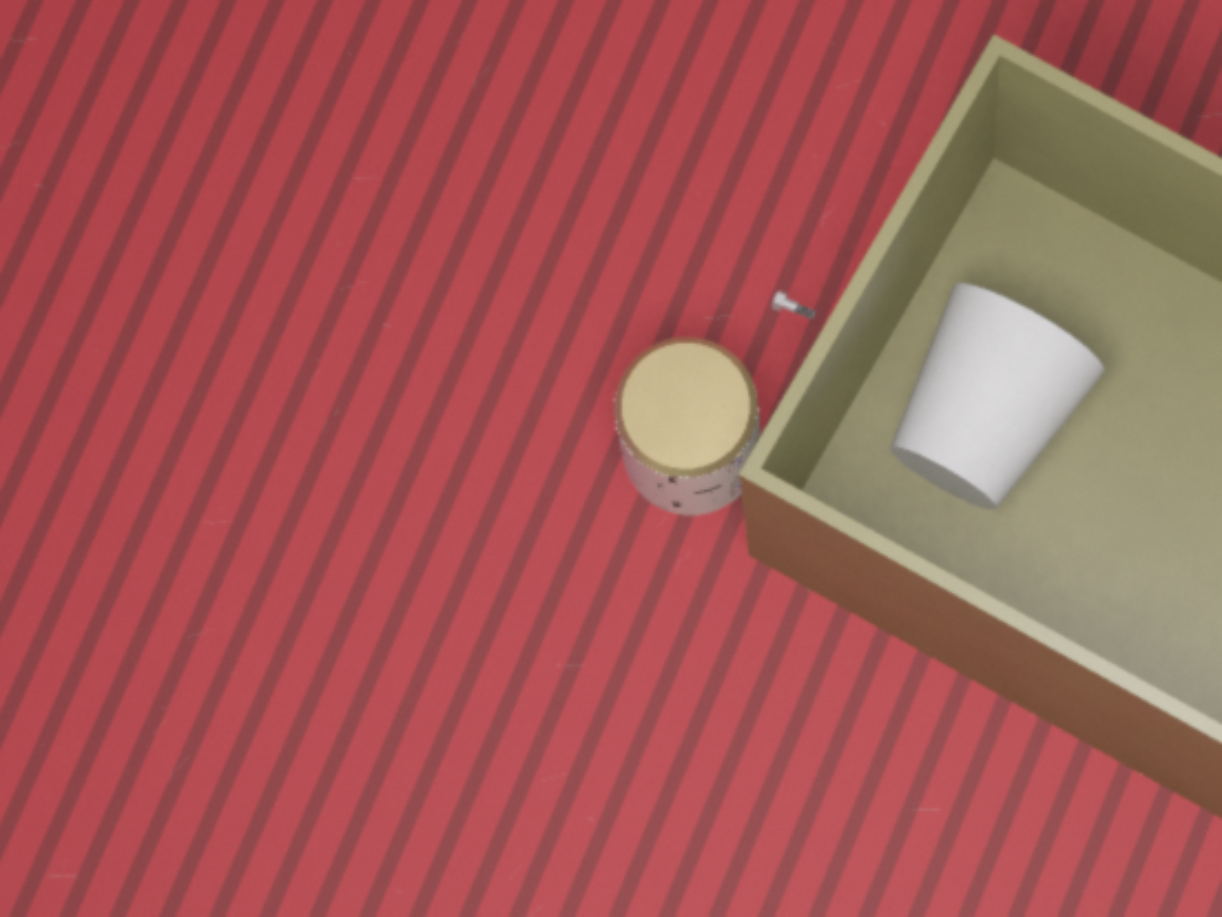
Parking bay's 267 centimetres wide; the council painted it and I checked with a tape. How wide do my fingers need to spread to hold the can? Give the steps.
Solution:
Depth ≈ 351.3 cm
Opposite edges: (619, 434), (758, 417)
Size in the image = √((758 − 619)² + (434 − 417)²) = 140 px
Focal length ≈ 6820 px
Actual size = depth × size in the image ÷ focal length = 351.3 × 140 ÷ 6820 = 7.2 cm
